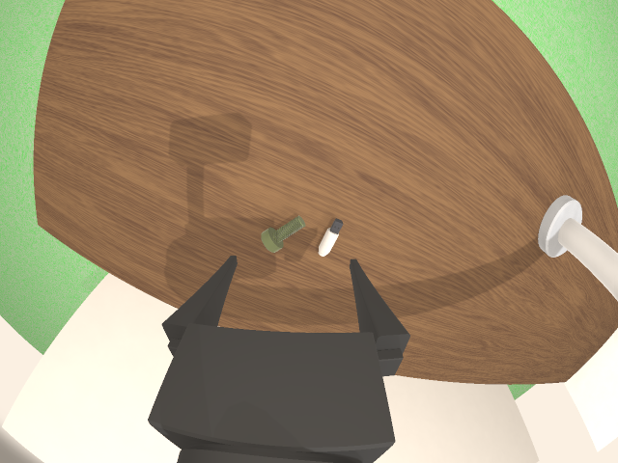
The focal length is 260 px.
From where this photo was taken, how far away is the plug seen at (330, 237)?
Roughly 23.8 cm.

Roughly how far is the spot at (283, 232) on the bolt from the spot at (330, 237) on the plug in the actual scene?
Roughly 4.4 cm.

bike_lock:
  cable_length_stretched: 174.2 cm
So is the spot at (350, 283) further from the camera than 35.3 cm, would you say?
No.

